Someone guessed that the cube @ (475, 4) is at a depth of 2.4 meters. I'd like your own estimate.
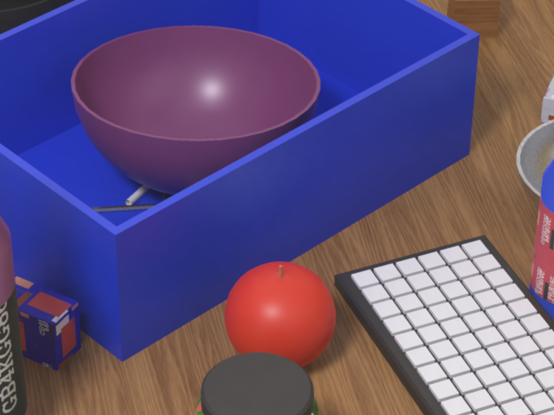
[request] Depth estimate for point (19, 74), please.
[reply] 1.58 meters
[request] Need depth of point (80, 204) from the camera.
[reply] 1.38 meters
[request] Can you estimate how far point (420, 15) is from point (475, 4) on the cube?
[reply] 0.17 meters
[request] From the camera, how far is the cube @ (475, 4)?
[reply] 1.75 meters
